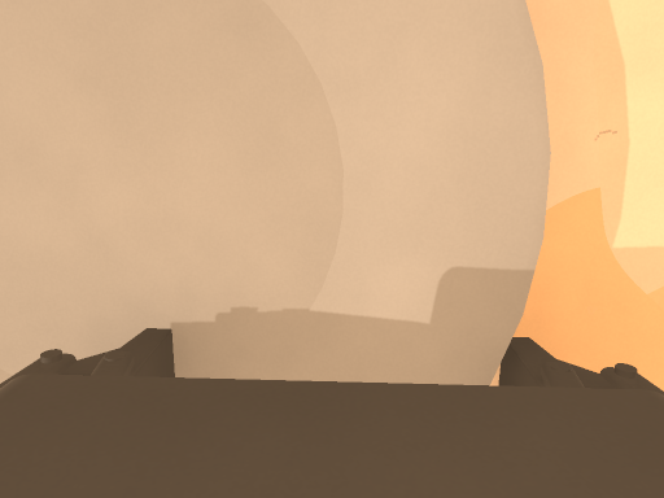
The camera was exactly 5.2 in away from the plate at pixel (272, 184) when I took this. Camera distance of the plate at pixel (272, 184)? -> 5.2 in
